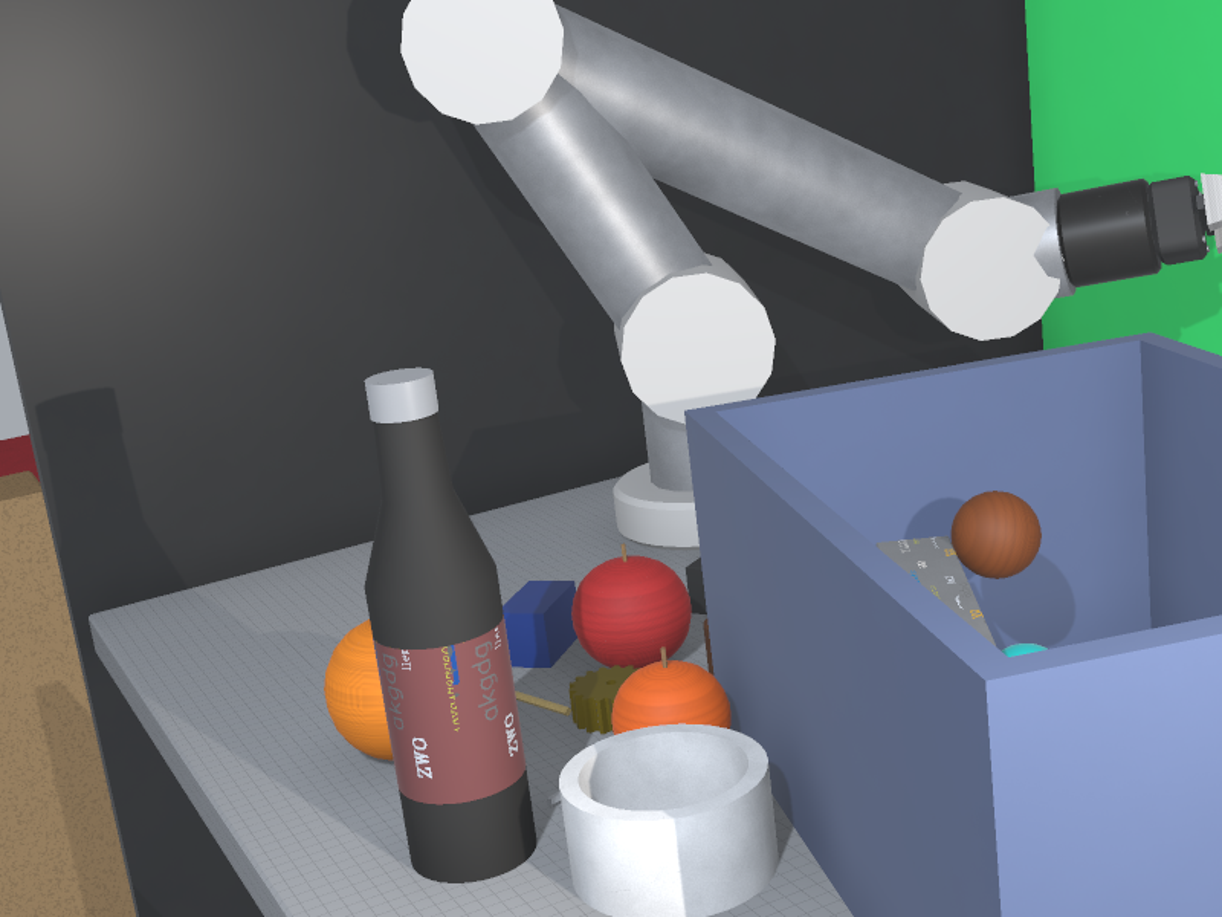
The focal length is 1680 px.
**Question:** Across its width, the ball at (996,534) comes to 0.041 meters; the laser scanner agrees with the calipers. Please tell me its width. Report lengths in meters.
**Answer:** 0.041

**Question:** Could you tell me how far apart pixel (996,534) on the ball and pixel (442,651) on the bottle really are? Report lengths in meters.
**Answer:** 0.265

